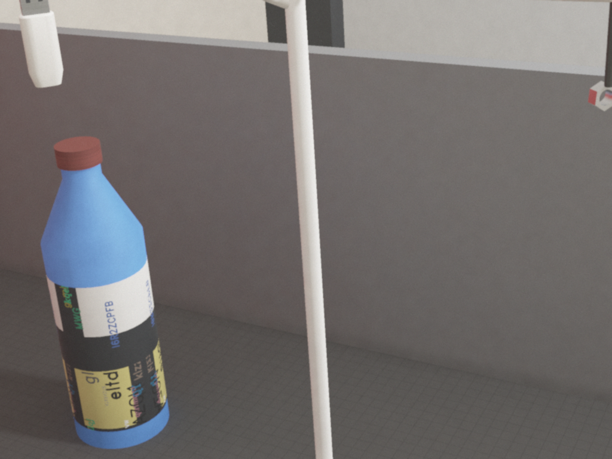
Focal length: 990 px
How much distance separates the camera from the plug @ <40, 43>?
In camera coordinates, the plug @ <40, 43> has a depth of 438 mm.
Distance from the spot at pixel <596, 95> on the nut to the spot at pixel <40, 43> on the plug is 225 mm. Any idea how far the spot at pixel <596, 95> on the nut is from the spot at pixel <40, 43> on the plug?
As the crow flies, the spot at pixel <596, 95> on the nut to the spot at pixel <40, 43> on the plug is 225 mm.
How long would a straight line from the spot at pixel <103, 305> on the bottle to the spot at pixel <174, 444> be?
In the real scene, the spot at pixel <103, 305> on the bottle and the spot at pixel <174, 444> are separated by 116 mm, point to point.
